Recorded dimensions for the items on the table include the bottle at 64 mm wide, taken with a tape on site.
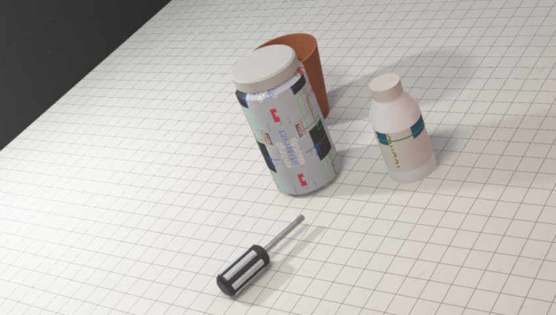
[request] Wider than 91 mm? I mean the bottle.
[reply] No.
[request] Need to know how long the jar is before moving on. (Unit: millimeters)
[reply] 210
